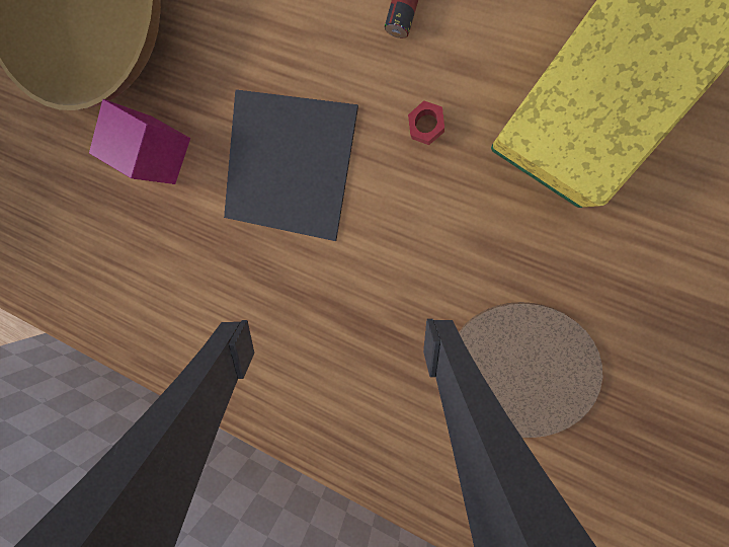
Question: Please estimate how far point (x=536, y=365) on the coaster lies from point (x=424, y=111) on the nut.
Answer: 16.5 cm.

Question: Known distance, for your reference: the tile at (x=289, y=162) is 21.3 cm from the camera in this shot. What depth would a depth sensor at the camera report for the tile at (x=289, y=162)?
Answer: 21.3 cm.

